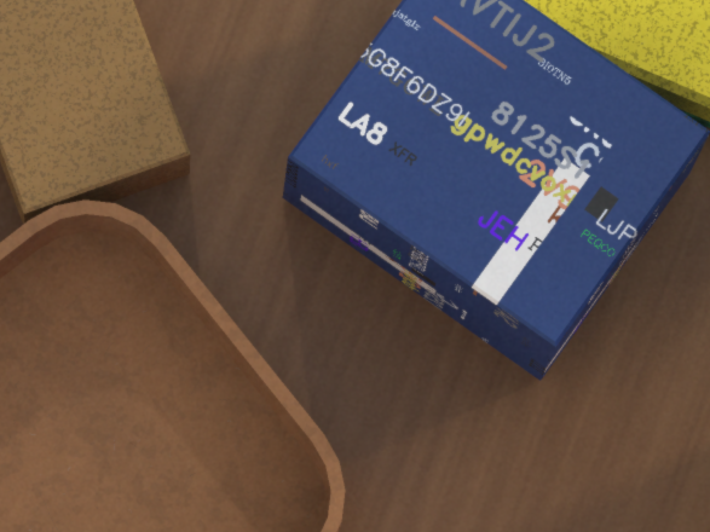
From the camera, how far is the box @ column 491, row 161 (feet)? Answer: 4.6ft.
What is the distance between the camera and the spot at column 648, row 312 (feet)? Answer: 4.8ft.
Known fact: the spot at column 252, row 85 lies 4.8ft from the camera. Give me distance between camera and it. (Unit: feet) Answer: 4.8ft.
